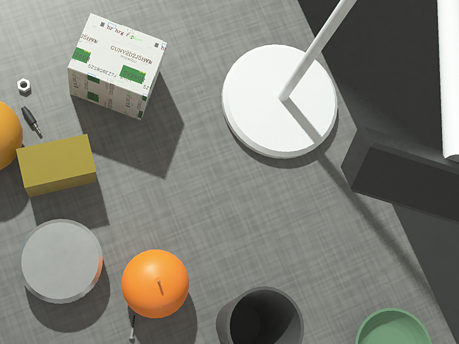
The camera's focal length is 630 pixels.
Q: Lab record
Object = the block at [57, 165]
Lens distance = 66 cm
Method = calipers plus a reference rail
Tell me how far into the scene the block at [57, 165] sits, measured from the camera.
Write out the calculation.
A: Distance from the camera: about 66.0 cm (as stated)
No estimate is needed, so the answer is 66.0 cm.
